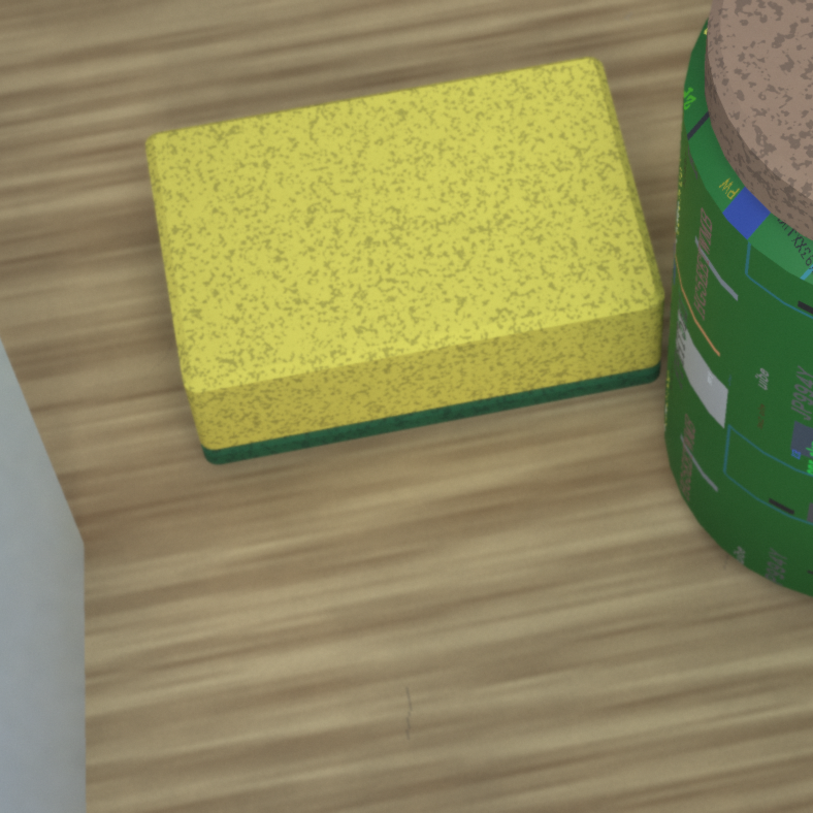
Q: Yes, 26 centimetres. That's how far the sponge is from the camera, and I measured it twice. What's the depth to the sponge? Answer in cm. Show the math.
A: Distance from the camera = 26.0 cm (from the question)
There's nothing to calculate: the depth is 26.0 cm.
